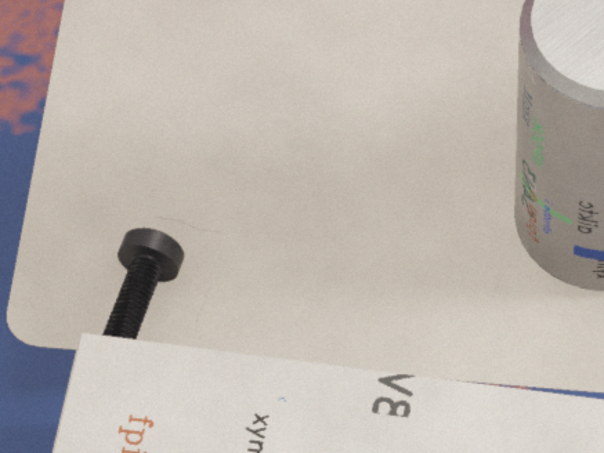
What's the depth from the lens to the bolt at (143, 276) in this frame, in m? 1.35 meters.
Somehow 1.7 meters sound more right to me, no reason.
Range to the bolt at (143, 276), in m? 1.35 meters.
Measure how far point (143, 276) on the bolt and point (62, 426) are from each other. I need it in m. 0.1 meters.
